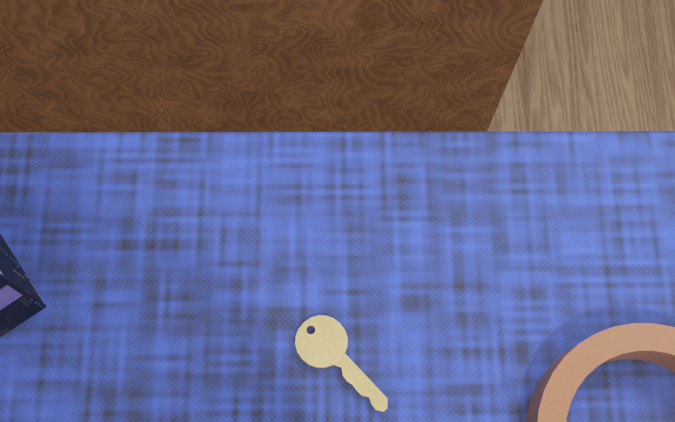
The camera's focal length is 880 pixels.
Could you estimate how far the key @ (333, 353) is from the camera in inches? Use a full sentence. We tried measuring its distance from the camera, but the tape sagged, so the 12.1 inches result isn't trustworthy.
The camera is separated from the key @ (333, 353) by 15.8 inches.
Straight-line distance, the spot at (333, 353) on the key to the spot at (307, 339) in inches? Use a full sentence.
Between the spot at (333, 353) on the key and the spot at (307, 339), the distance is 0.5 inches.
